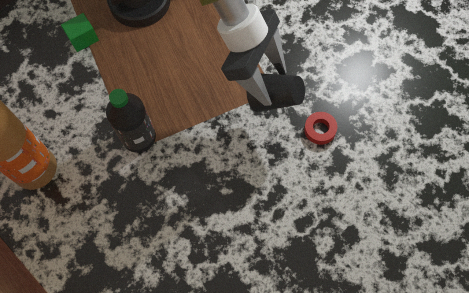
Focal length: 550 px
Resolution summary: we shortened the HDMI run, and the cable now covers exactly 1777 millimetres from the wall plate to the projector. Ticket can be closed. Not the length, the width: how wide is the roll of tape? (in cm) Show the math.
Depth: about 106.2 cm
Edge pixels: (305, 125), (336, 131)
Apparent span = sqrt((336 - 305)^2 + (131 - 125)^2) = 32 px
Actual span = depth * apparent span / focal length = 106.2 * 32 / 550 = 6.2 cm
